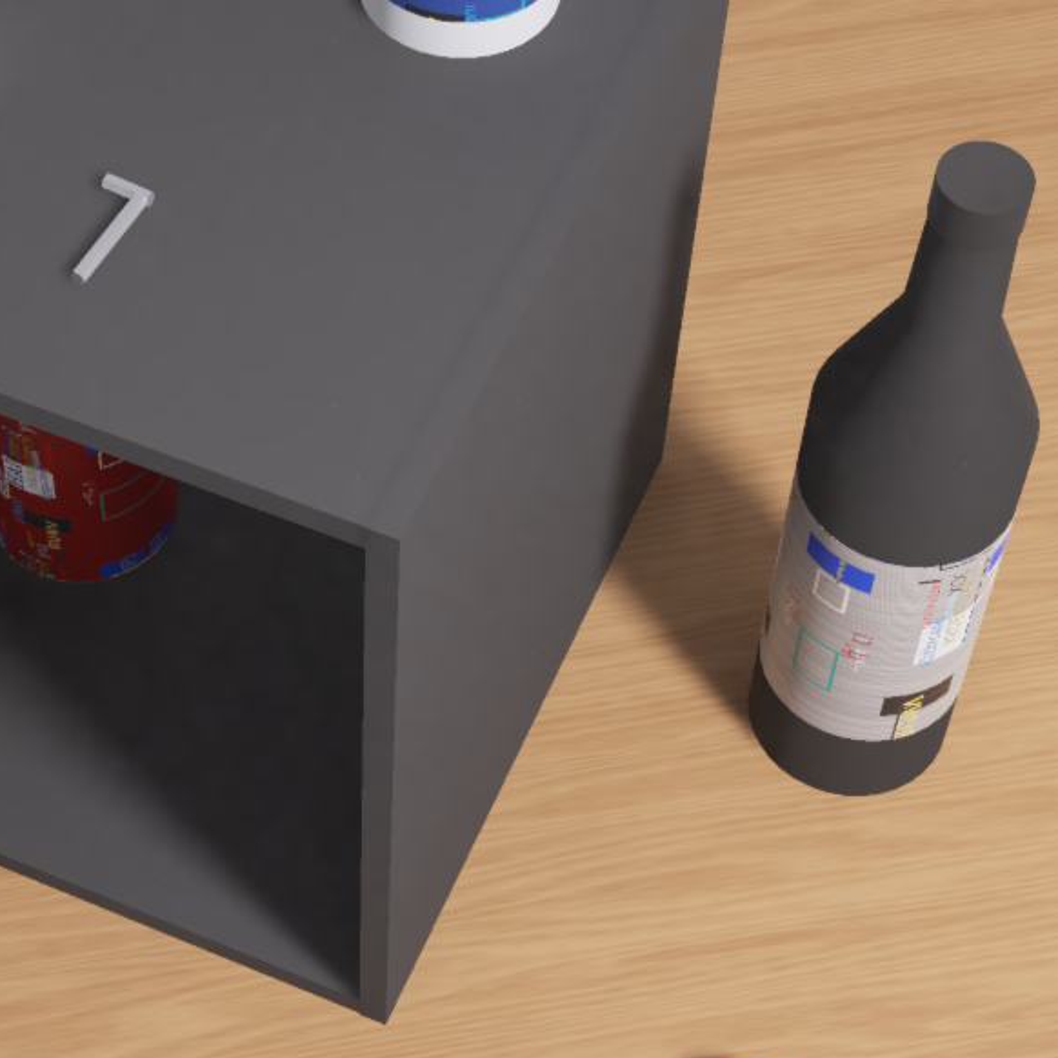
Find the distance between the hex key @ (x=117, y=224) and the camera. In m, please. 0.888 m.
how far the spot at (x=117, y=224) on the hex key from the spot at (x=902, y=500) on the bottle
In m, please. 0.276 m.
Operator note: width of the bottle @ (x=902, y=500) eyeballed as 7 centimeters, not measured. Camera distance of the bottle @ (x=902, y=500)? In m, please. 0.975 m.
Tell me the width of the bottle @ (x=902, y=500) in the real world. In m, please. 0.075 m.
